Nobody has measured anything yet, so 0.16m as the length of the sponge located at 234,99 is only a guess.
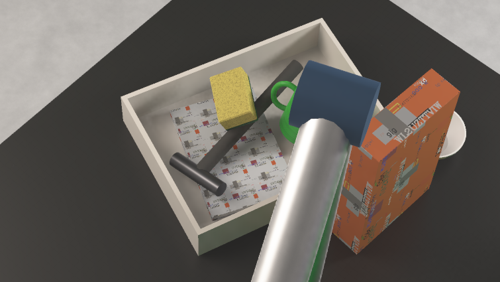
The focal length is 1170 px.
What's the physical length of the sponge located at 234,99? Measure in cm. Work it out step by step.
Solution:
Distance: about 203.3 cm
Edge pixels: (227, 71), (239, 126)
Span in the image = sqrt((239 - 227)^2 + (126 - 71)^2) = 56 px
Real span = distance * span in the image / focal length = 203.3 * 56 / 1170 = 9.7 cm
